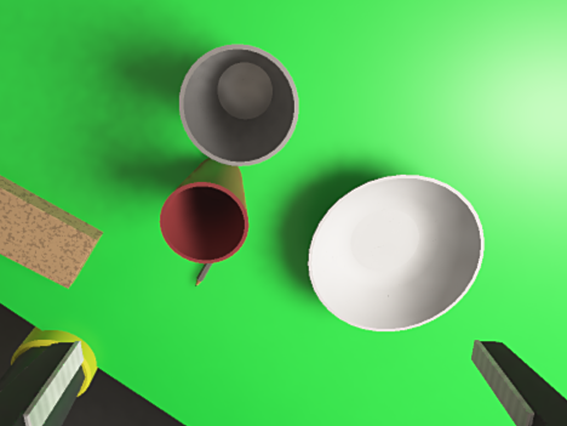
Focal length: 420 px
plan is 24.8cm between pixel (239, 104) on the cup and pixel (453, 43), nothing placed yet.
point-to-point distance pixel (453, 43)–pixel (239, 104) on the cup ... 20.3cm.
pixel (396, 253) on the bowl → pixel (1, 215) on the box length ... 40.2cm.
